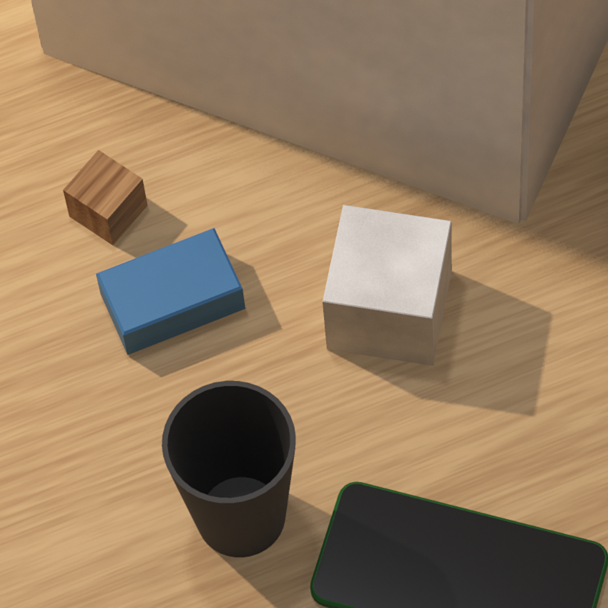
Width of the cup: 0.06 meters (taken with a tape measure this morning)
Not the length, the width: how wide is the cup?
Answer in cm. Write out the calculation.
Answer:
Real size ≈ 6.0 cm (given)
No estimate is needed, so the answer is 6.0 cm.
